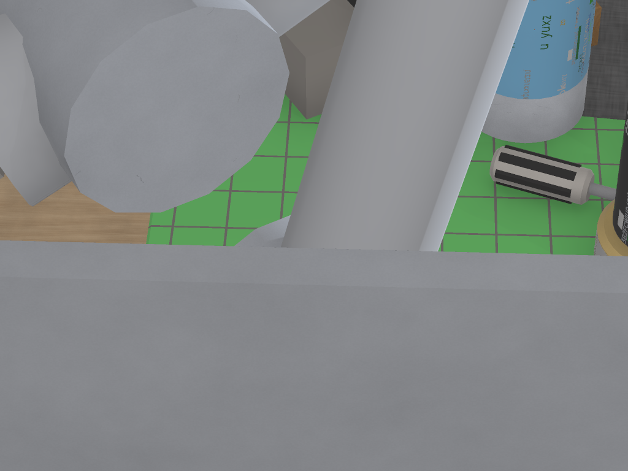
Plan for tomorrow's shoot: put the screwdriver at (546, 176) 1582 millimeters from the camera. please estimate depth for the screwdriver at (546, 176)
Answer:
~1354 millimeters.
